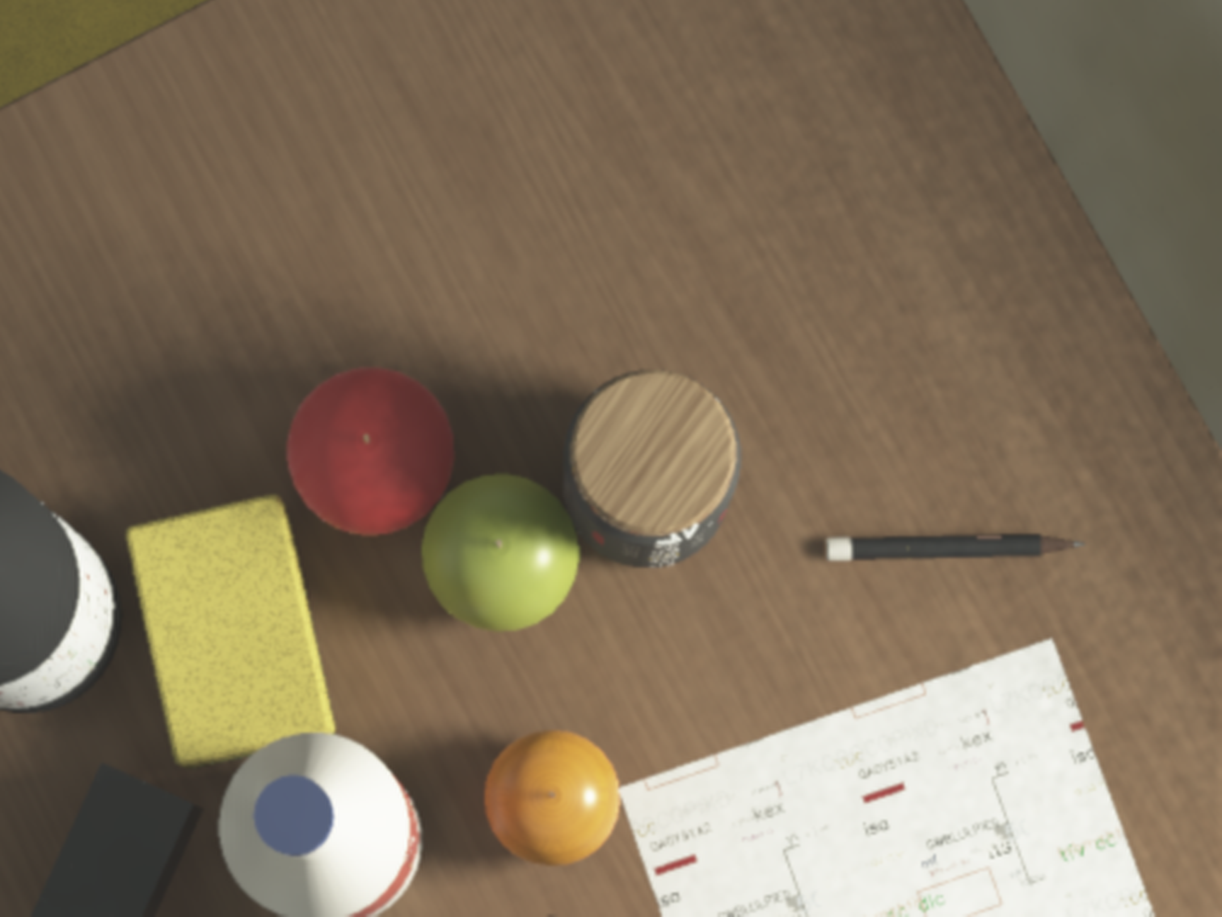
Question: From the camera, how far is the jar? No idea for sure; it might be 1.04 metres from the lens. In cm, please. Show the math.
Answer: Physical span ≈ 7.5 cm
Endpoints: (563, 468), (738, 468)
Span in the image = 738 - 563 = 175 px
Focal length ≈ 3770 px
Depth = focal length × physical span / span in the image = 3770 × 7.5 / 175 = 161.6 cm
